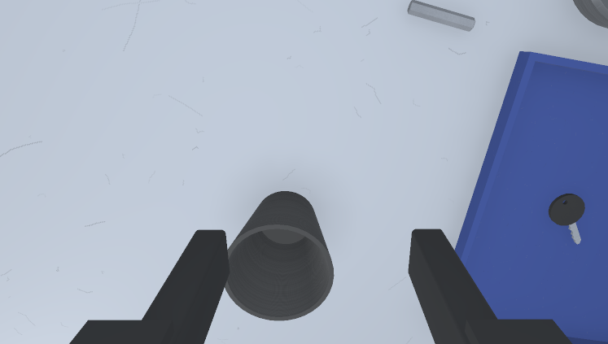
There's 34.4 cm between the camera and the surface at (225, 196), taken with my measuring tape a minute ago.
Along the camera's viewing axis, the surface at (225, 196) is 34.4 cm out.
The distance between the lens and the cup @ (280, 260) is 33.2 cm.
